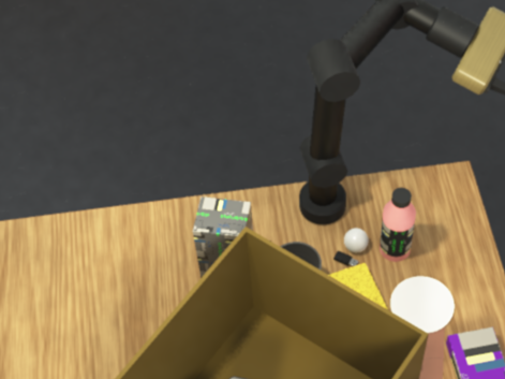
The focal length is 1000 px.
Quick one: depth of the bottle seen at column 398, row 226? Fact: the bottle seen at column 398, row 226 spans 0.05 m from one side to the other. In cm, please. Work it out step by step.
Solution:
Actual size = 5.0 cm (as stated)
Edges: (381, 222), (412, 226)
Apparent size = √((412 - 381)² + (226 - 222)²) = 31 px
Distance from the camera = focal length × actual size / apparent size = 1000 × 5.0 / 31 = 161.3 cm
